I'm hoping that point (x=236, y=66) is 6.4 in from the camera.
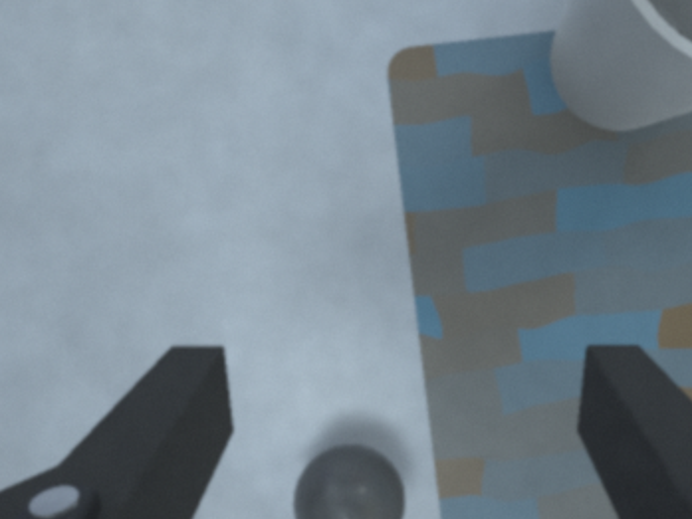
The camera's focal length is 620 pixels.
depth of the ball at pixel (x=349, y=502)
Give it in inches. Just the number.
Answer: 7.8
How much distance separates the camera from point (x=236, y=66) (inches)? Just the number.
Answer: 9.7
